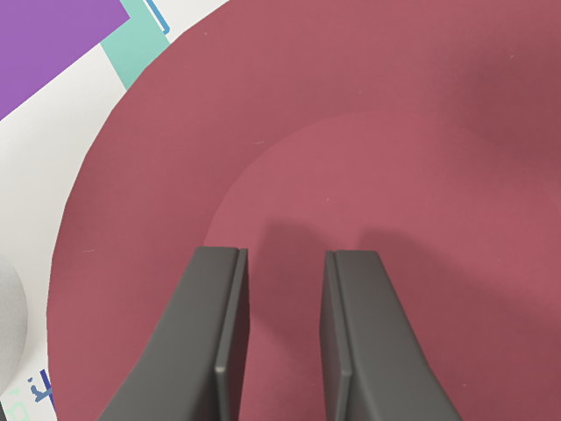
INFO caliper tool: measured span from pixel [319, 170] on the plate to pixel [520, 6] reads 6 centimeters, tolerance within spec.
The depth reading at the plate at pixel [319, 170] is 11 centimeters.
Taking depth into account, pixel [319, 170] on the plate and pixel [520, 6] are 6 centimeters apart.
